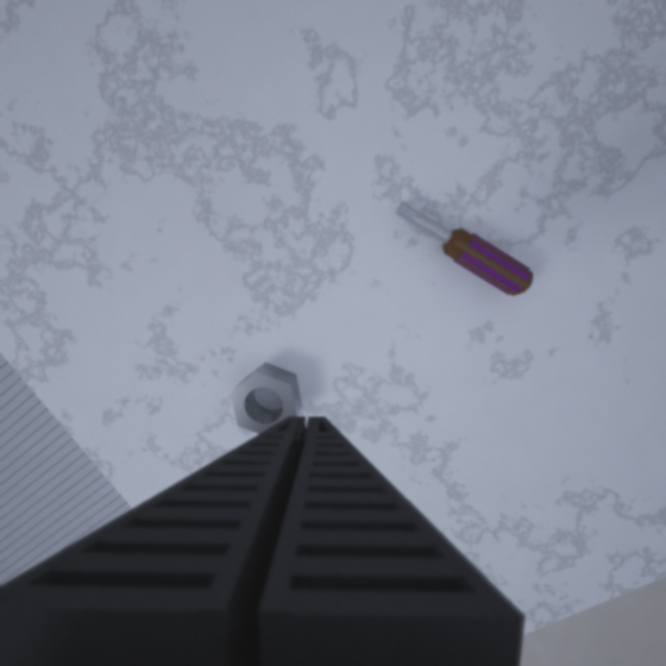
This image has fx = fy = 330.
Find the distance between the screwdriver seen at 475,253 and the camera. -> about 18 centimeters
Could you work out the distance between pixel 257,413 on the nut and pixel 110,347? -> about 11 centimeters
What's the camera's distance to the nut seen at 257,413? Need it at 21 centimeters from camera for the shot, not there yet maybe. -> about 21.5 centimeters
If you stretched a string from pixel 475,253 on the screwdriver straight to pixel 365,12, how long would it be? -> about 14 centimeters
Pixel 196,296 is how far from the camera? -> about 21.2 centimeters
